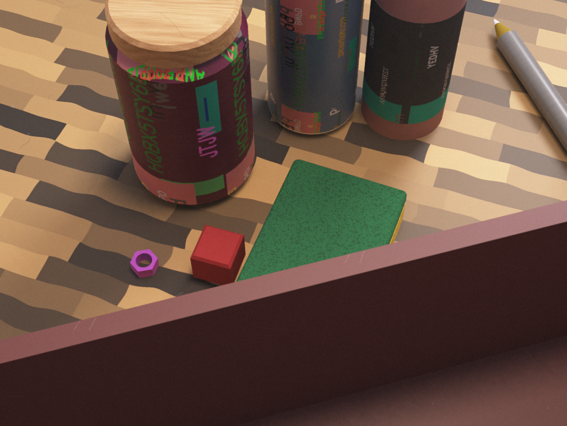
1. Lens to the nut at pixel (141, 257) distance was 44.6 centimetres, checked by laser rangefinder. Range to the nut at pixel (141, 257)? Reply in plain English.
Based on your figure, 44.6 centimetres.
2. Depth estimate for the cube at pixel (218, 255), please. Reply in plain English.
The camera is 42.6 centimetres from the cube at pixel (218, 255).
